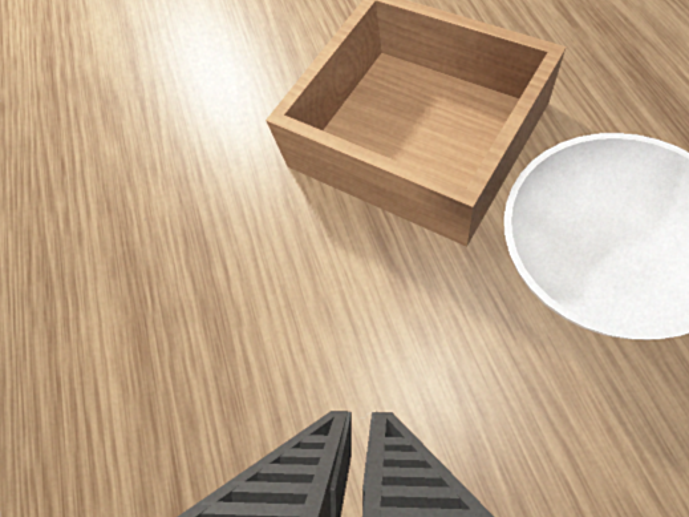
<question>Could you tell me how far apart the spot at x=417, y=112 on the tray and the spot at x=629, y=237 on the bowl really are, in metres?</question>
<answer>0.14 m</answer>
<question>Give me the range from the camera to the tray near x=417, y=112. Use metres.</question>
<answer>0.279 m</answer>
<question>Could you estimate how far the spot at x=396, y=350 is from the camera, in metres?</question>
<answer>0.218 m</answer>
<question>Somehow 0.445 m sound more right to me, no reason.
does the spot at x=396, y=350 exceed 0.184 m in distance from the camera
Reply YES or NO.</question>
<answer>YES</answer>
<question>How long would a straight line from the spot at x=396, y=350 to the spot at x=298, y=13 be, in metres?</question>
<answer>0.26 m</answer>
